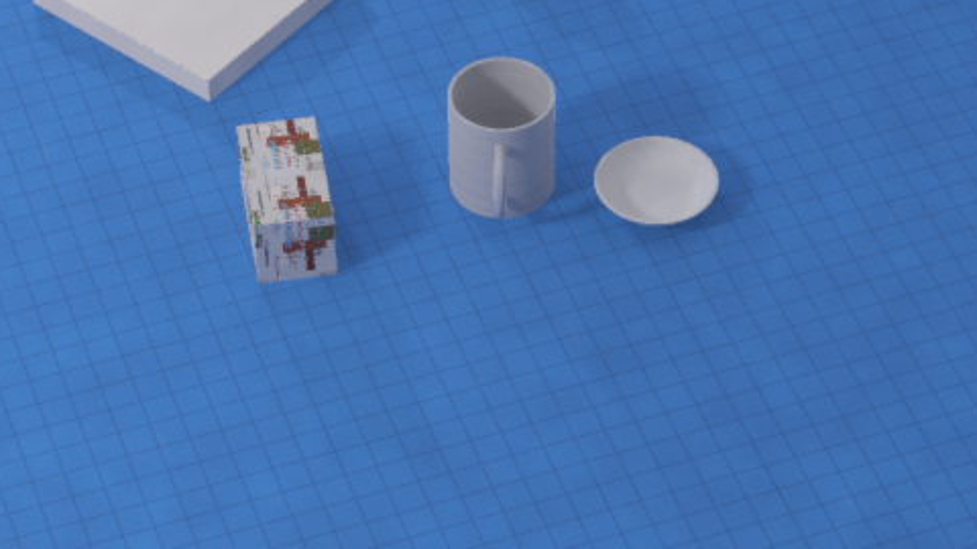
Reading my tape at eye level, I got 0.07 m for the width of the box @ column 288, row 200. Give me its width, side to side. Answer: 0.07 m
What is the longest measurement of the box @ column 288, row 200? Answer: 0.14 m
